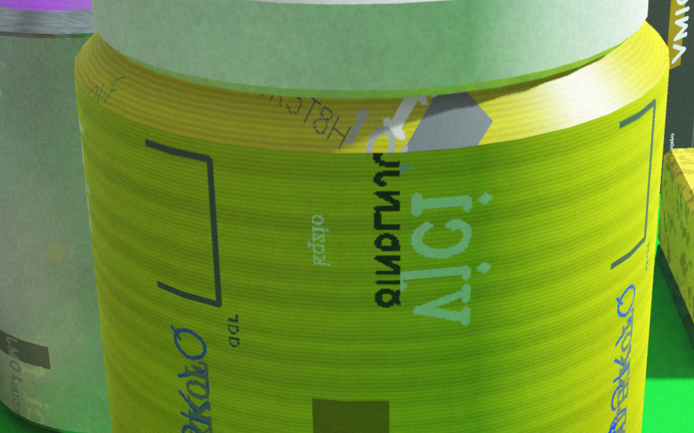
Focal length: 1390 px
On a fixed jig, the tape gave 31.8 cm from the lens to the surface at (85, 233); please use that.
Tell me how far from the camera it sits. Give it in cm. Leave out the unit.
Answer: 31.8
